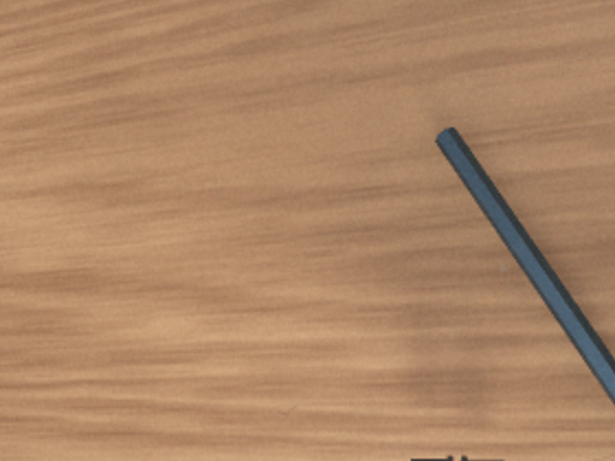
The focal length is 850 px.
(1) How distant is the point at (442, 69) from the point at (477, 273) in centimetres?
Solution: Roughly 3.2 cm
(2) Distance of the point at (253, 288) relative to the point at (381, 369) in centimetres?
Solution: Roughly 2.7 cm
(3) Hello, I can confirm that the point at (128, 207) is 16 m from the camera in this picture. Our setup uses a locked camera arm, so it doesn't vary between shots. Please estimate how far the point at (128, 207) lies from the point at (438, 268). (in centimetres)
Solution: Roughly 6 cm
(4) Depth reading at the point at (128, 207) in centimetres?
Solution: Roughly 15.7 cm. The 16 m figure must have the wrong number or unit.
